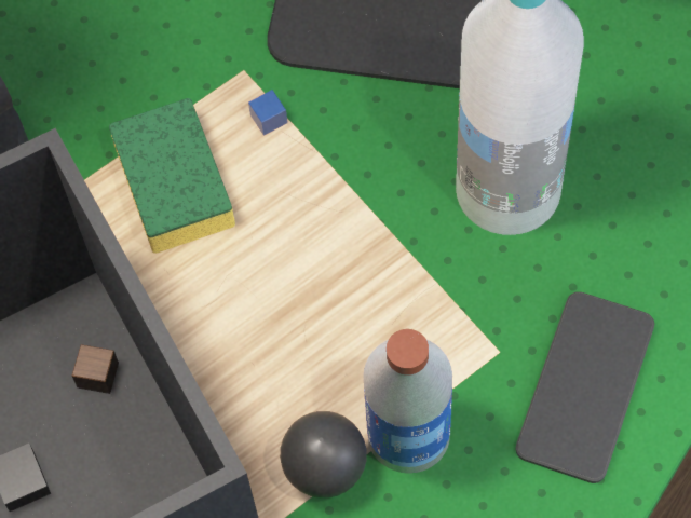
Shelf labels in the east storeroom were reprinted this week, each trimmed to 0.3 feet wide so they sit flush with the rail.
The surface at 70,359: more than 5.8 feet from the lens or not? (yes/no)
no

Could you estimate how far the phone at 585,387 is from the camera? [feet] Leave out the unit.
4.7

